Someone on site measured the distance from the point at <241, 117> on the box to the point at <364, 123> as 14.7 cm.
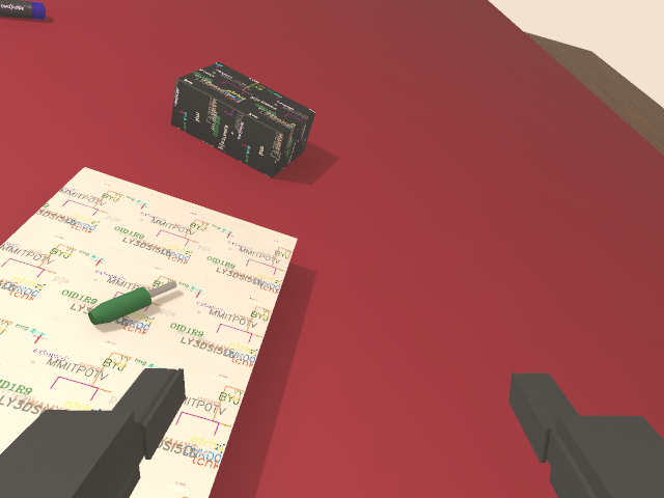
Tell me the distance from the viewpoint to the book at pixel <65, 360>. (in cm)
19.8 cm.
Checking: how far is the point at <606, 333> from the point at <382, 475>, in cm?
20.2 cm.
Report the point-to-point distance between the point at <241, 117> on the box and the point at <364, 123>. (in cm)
14.7 cm.
